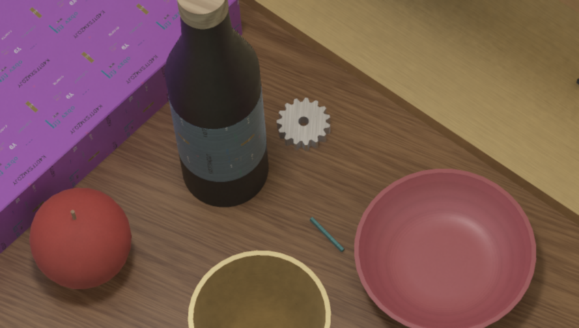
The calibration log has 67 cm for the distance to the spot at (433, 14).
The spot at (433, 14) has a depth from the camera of 67 cm.
